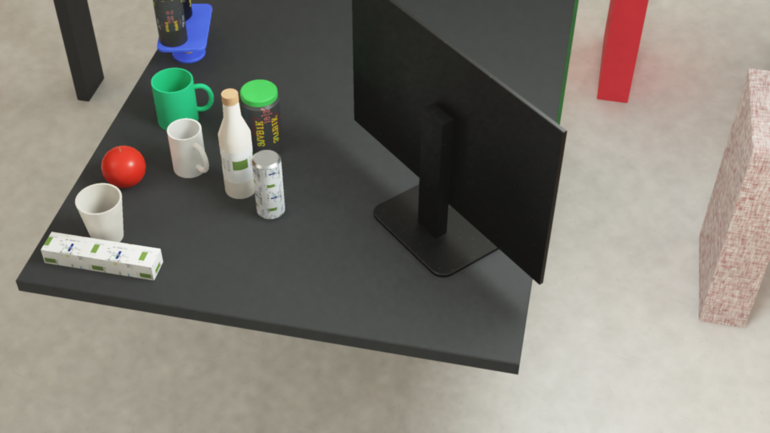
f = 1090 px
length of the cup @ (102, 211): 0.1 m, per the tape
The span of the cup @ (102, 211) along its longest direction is 0.1 m.
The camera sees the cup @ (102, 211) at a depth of 2 m.
